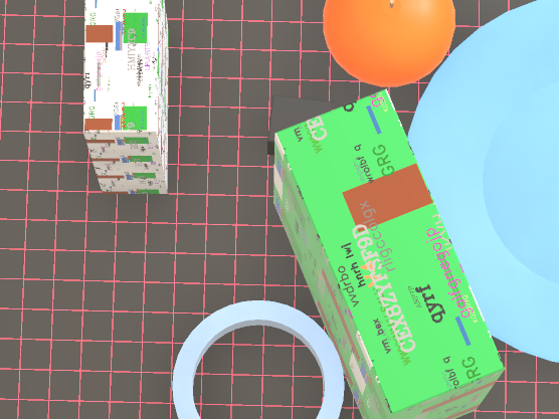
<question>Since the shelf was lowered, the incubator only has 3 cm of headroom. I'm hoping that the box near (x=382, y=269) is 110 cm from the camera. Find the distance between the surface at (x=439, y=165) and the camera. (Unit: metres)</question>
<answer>Its depth is about 1.64 metres.</answer>
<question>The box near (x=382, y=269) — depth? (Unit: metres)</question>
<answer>Approximately 1.44 metres.</answer>
